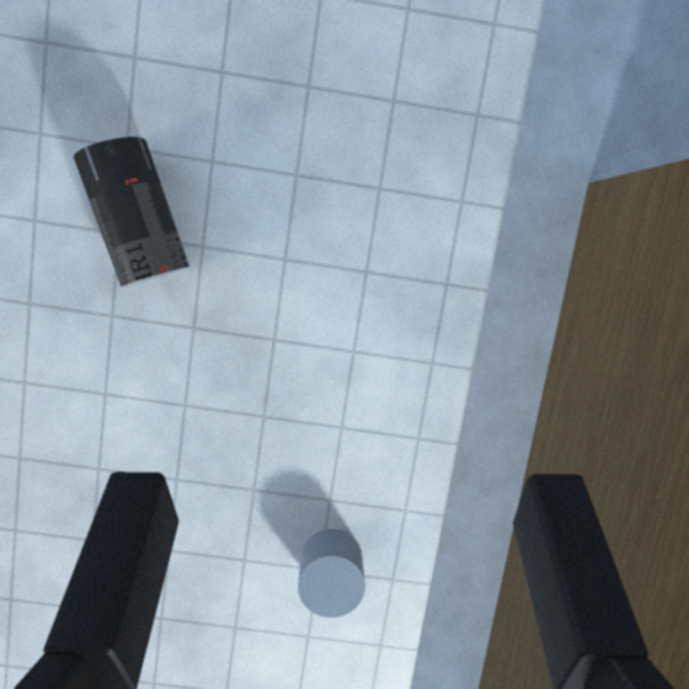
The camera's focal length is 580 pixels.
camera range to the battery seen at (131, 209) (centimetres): 25.4
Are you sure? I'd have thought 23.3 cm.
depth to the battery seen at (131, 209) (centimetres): 25.4
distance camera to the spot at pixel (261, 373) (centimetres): 30.1
